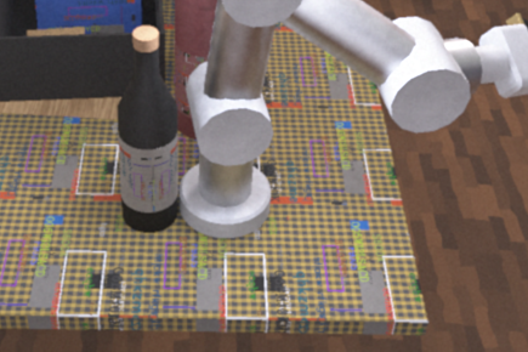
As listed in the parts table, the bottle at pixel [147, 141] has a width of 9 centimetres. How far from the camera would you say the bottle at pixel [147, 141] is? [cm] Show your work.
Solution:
Physical span ~ 9.0 cm (from the question)
Edge pixels: (117, 130), (176, 128)
Apparent span = sqrt((176 - 117)**2 + (130 - 128)**2) = 59 px
Focal length ~ 960 px
Depth = focal length * physical span / apparent span = 960 * 9.0 / 59 = 146.4 cm
